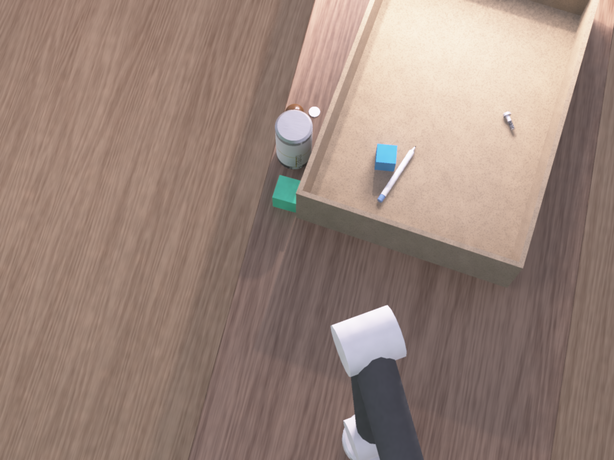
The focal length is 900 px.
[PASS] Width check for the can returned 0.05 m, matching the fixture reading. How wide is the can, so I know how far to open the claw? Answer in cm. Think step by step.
True size = 5.0 cm (given)
There's nothing to calculate: the width is 5.0 cm.
